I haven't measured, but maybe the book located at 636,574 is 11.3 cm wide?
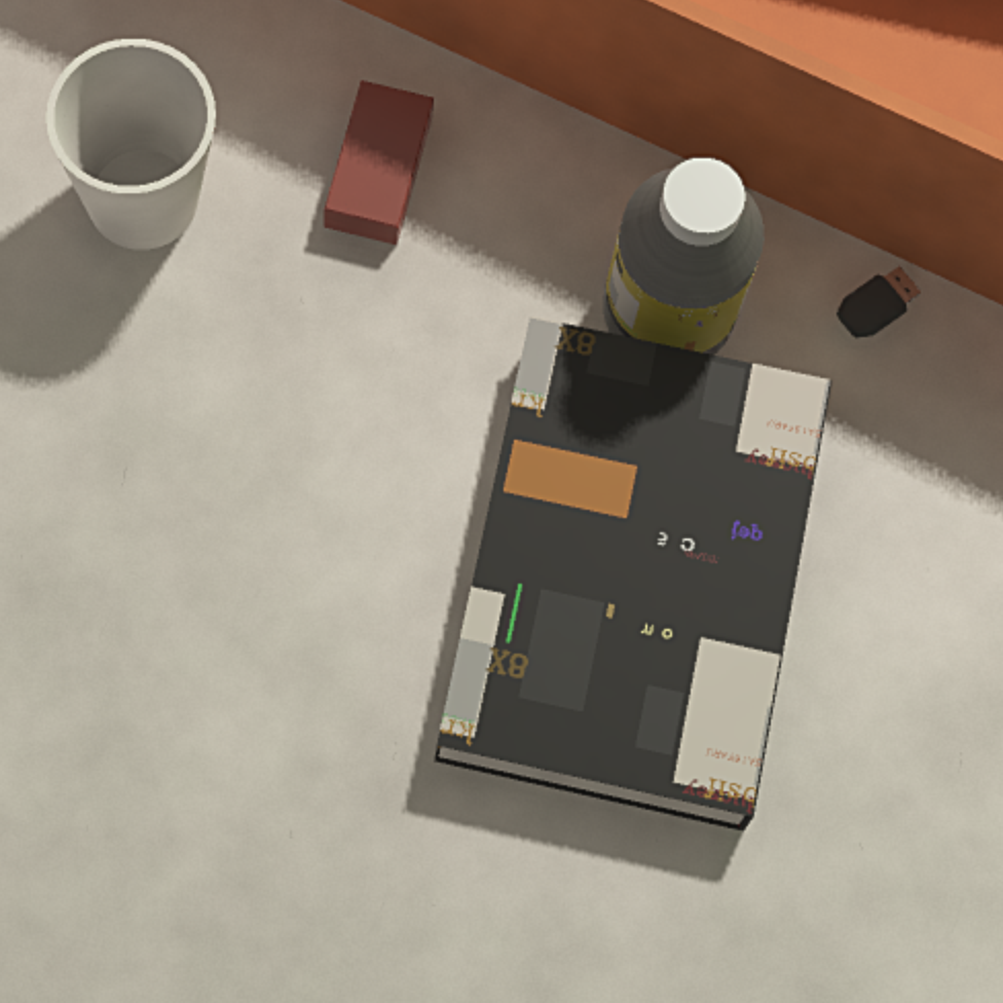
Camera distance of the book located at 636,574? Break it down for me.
Physical span: about 12.0 cm
Edges: (482, 540), (790, 606)
Span in pixels = sqrt((790 - 482)^2 + (606 - 540)^2) = 315 px
Focal length: about 3040 px
Depth = focal length * physical span / span in pixels = 3040 * 12.0 / 315 = 115.8 cm
